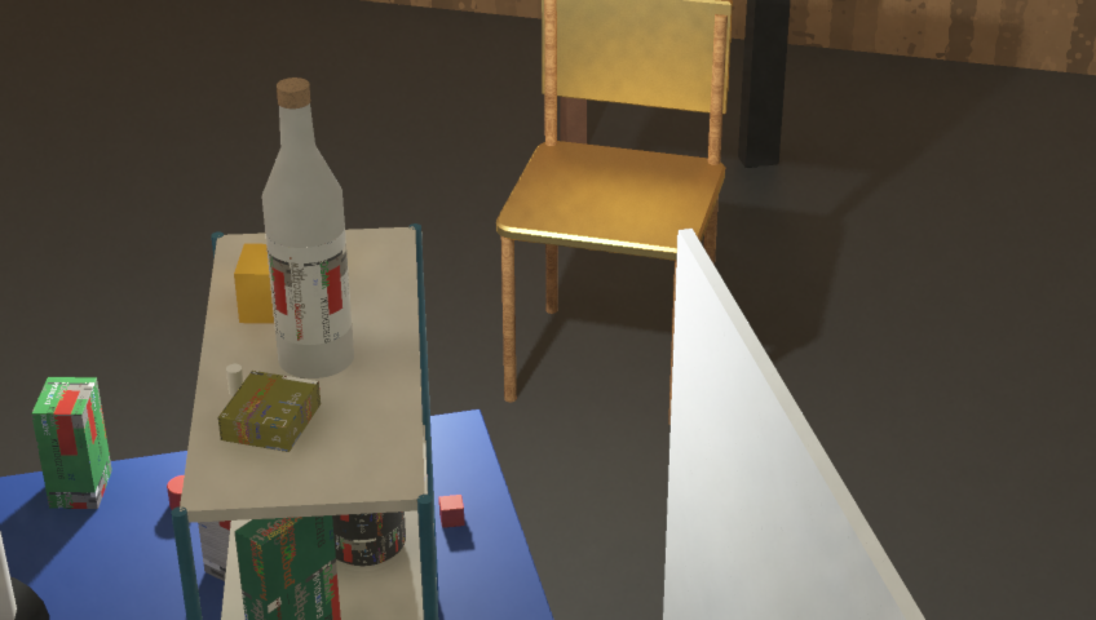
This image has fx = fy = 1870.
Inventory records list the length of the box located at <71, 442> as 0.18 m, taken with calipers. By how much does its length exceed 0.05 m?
Going by the figure you gave, it's 0.13 m.
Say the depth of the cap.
That's 1.79 m.
